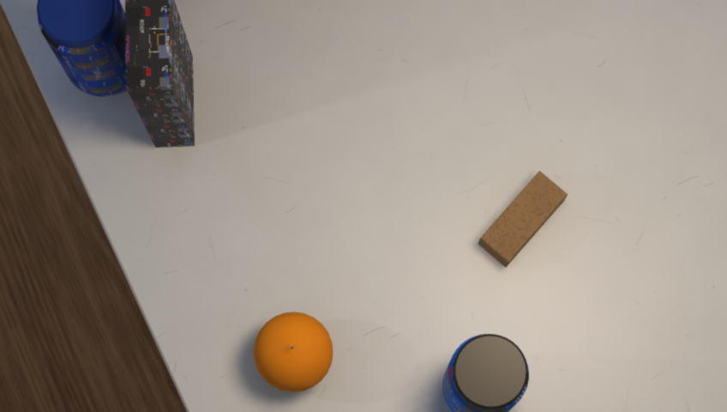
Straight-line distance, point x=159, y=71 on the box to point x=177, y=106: 0.06m.
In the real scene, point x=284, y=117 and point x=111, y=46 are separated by 0.19m, point to point.
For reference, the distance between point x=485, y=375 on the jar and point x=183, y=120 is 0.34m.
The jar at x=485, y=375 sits 1.31m from the camera.
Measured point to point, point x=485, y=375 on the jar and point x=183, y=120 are 0.34m apart.
